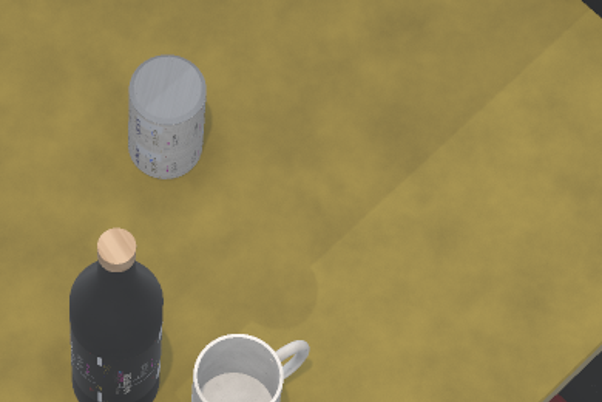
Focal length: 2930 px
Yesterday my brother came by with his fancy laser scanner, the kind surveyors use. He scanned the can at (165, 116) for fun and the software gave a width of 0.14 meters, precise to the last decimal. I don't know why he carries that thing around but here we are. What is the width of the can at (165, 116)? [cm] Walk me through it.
Actual size = 14.0 cm (from the question)
Answer: 14.0 cm
